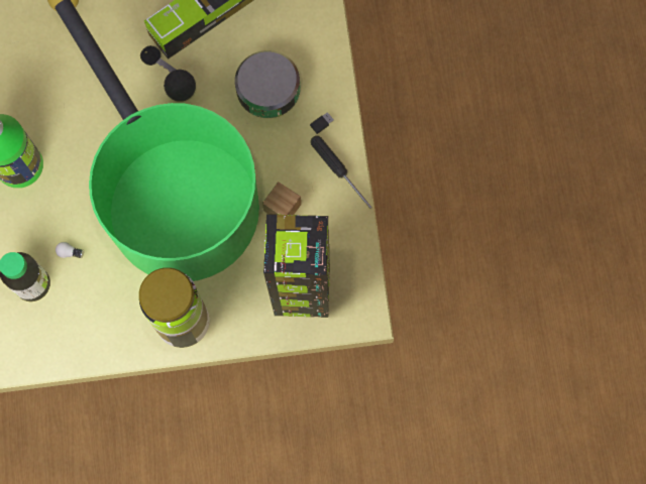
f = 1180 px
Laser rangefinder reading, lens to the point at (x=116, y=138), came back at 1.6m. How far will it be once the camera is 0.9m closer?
0.7m
